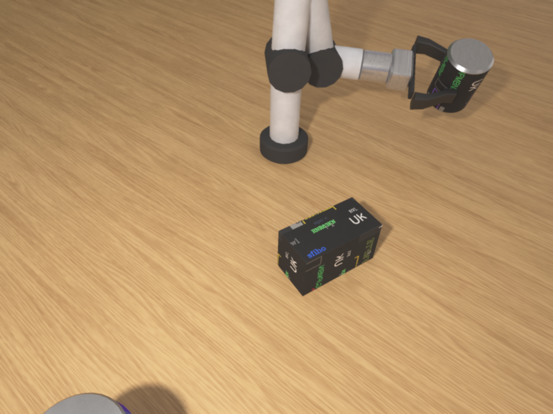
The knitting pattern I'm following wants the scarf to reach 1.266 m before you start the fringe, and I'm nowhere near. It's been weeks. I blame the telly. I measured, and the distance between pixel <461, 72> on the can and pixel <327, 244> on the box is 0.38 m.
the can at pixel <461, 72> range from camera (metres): 0.7
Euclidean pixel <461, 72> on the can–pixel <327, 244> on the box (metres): 0.38
